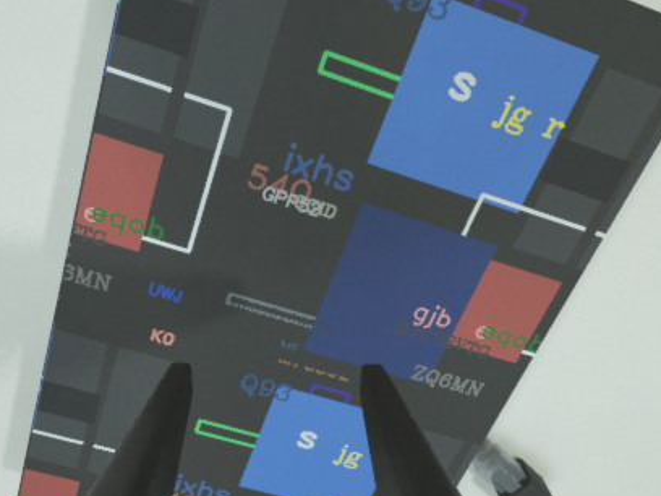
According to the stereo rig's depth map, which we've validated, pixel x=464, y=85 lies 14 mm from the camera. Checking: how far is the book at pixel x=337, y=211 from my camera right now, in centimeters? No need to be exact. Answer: 15 centimetres
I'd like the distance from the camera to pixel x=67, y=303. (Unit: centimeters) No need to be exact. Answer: 16 centimetres
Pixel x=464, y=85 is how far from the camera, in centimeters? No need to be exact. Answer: It looks closer to 14 centimetres, so I'd double-check that 14 mm.
